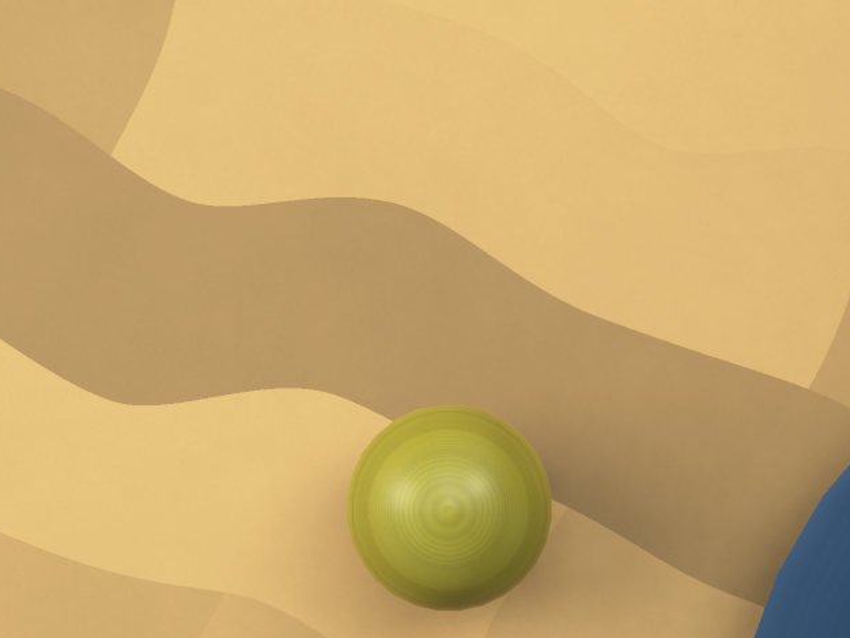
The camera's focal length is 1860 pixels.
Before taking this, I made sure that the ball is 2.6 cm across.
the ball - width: 2.6 cm
